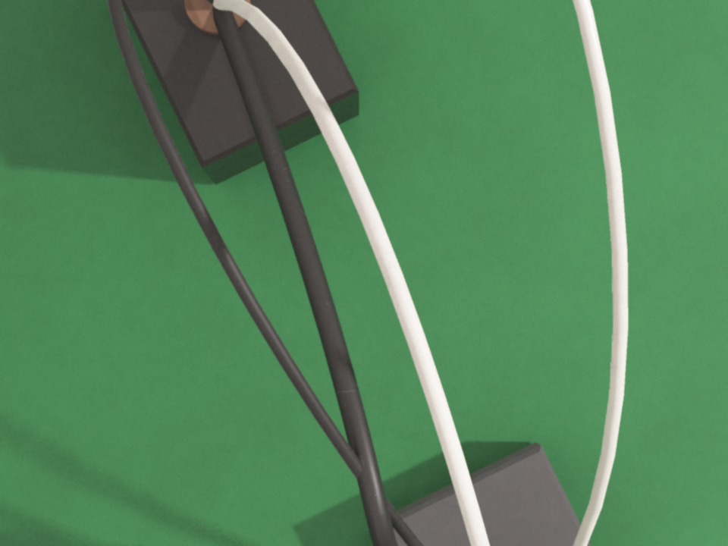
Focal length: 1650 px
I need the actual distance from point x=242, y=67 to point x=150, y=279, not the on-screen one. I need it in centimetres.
approx 13.3 cm
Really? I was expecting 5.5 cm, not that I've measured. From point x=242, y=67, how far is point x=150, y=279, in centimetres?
13.3 cm or so.
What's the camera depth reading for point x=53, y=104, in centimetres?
Close to 75.6 cm.
